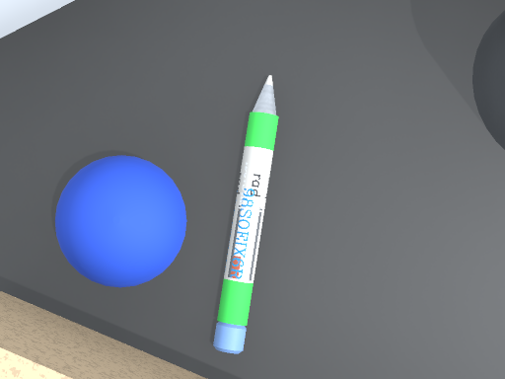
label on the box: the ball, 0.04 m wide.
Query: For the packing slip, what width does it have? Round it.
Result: 0.04 m wide.
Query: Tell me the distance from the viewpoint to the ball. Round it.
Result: The camera is 0.24 m from the ball.
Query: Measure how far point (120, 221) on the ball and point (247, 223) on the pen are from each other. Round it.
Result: 0.05 m
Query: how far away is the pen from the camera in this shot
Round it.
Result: Depth: 0.27 m.
